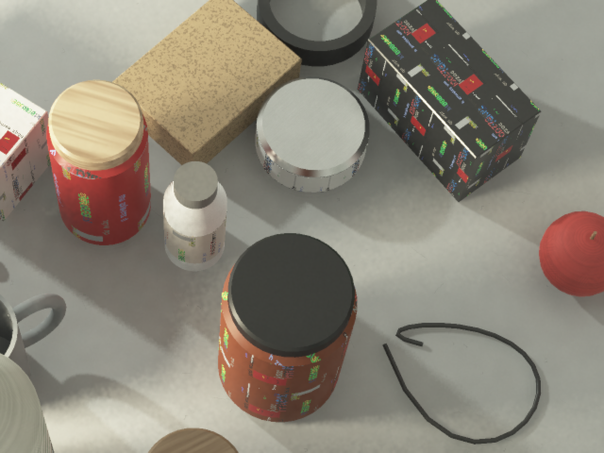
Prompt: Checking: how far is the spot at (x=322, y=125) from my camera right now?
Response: 114.3 centimeters

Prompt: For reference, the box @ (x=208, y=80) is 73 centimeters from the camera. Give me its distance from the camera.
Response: 73 centimeters

